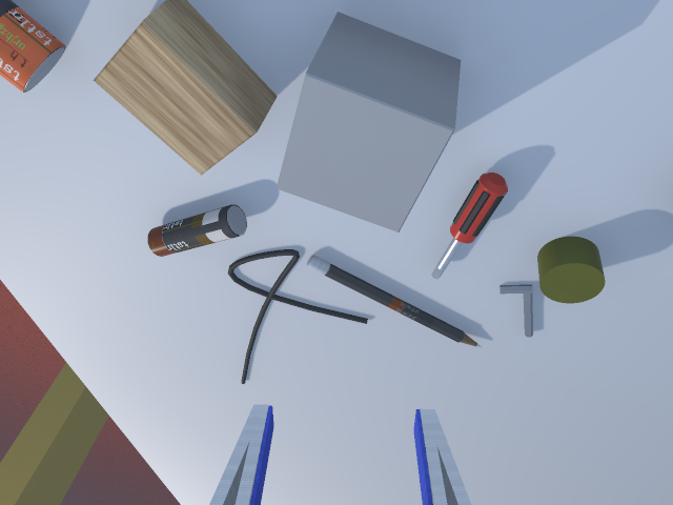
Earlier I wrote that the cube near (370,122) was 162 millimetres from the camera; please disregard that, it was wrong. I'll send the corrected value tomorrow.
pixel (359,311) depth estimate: 392 millimetres.
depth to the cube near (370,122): 203 millimetres.
